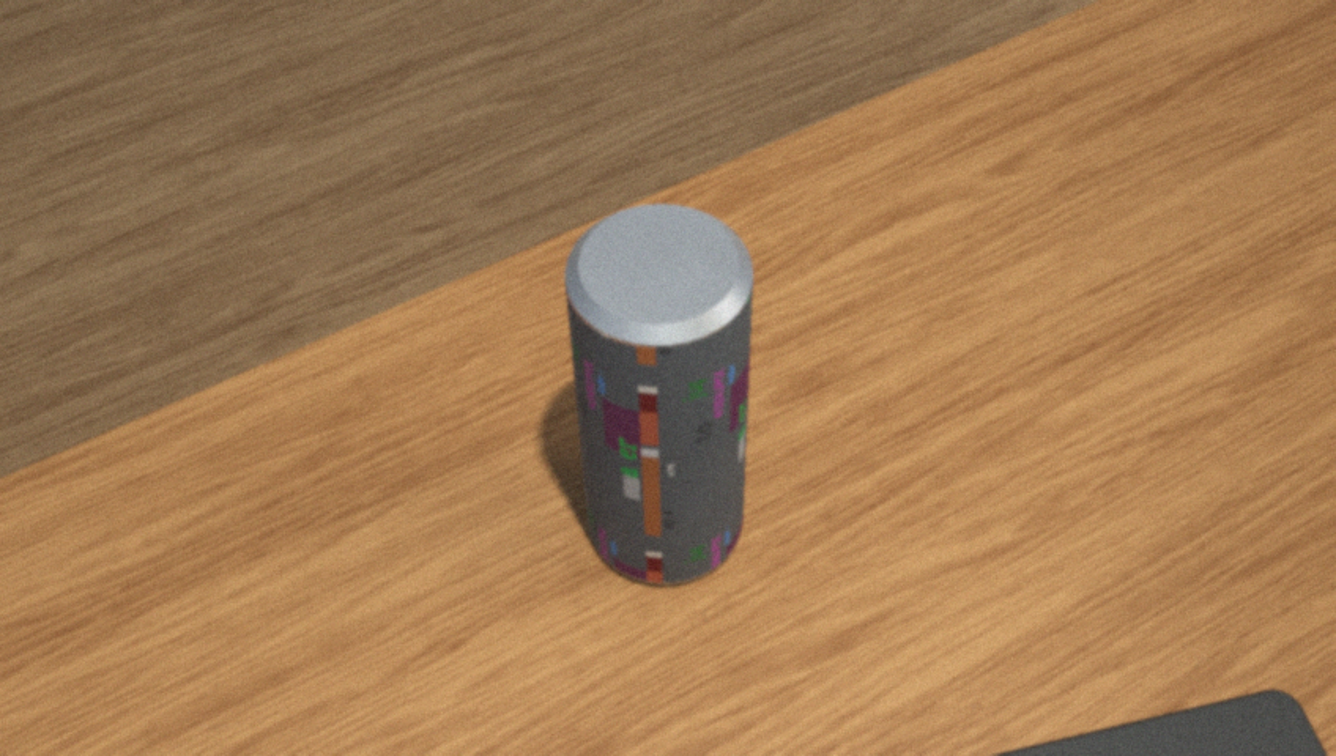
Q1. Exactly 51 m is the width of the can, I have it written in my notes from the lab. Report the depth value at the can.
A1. 461mm

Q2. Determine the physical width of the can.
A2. About 51mm, going by the photo. Is 51 m a typo?

